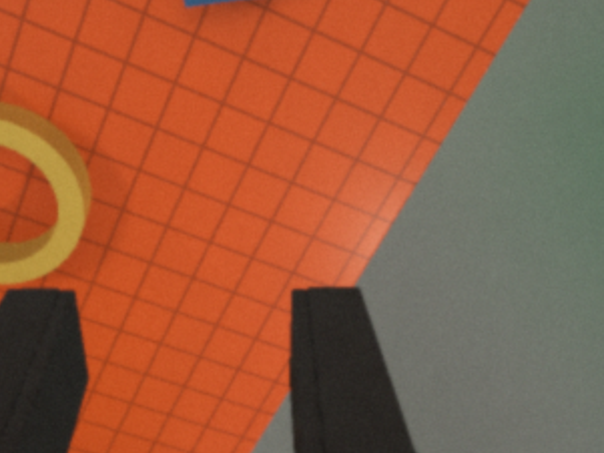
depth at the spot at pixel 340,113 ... 402 millimetres
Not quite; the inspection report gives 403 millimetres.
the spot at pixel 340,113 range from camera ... 403 millimetres
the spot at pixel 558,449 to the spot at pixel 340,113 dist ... 1414 millimetres
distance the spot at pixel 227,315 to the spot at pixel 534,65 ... 872 millimetres
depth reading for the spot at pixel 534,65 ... 1160 millimetres
